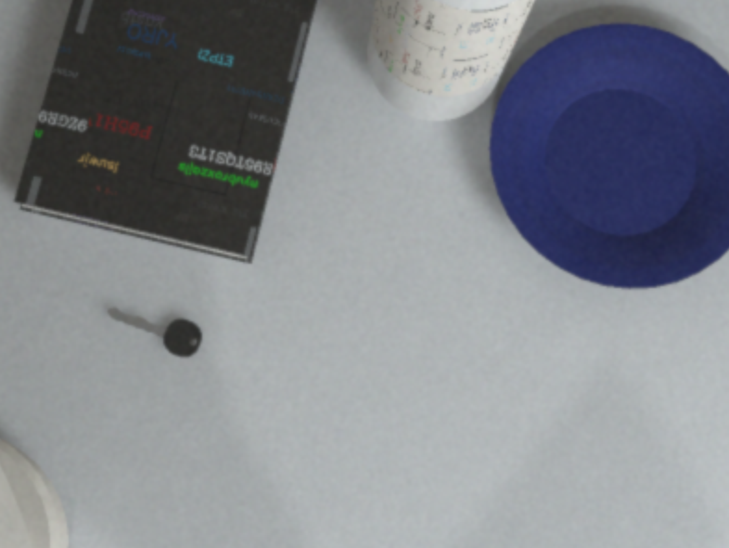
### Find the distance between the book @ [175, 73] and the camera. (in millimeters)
705mm.

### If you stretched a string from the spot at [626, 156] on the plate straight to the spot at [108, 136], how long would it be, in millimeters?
284mm.

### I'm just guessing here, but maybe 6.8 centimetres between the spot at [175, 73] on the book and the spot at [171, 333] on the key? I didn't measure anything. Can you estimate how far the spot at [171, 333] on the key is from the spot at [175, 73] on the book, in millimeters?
142mm.

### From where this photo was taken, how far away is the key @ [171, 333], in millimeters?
688mm.

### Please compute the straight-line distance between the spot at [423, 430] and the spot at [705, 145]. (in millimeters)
223mm.

